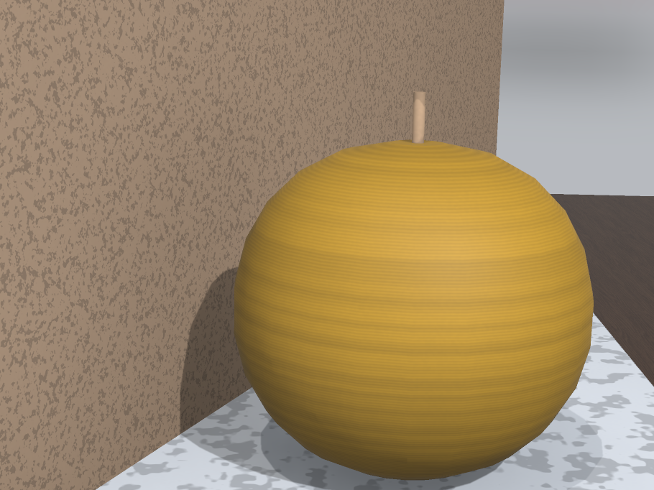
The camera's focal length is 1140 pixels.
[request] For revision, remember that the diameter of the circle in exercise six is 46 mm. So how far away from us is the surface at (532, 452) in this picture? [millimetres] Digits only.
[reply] 250
